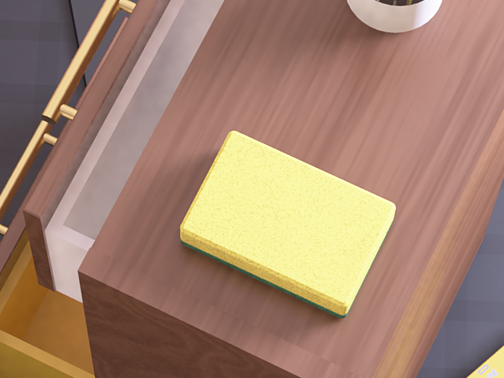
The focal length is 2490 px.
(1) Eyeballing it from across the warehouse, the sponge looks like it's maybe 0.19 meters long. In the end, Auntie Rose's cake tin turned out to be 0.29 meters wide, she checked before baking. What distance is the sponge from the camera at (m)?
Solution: Close to 1.43 meters.
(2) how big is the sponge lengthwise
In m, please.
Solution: Estimated 0.11 meters.
